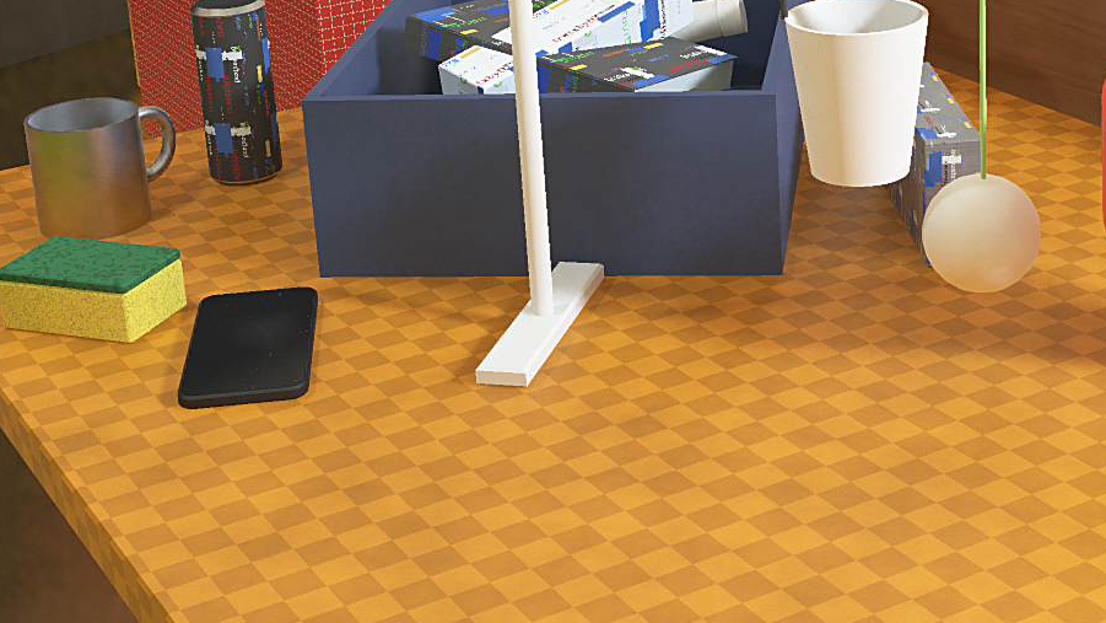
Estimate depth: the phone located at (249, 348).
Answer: Approximately 49.3 inches
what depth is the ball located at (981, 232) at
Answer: Approximately 45.7 inches
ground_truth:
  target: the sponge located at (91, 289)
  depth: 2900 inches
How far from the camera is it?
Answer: About 50.5 inches, going by the photo. Is 2900 inches a typo?
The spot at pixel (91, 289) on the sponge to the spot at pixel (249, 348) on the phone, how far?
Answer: Approximately 4.4 inches
